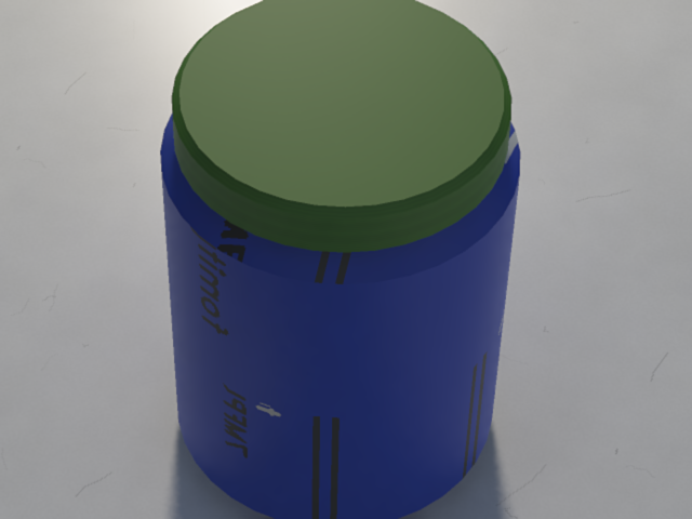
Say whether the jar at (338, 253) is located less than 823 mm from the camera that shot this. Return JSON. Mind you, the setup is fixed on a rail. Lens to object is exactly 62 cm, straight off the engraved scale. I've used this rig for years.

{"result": true}

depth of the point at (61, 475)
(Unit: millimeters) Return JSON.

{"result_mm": 738}

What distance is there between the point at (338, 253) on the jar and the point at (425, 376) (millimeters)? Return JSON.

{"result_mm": 67}

